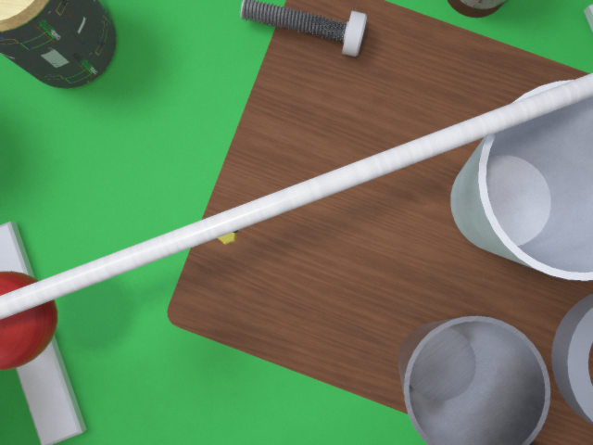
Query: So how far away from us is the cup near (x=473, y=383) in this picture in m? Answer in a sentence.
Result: The depth is 0.393 m.
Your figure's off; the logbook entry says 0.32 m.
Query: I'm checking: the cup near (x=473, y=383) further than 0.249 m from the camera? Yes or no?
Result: yes
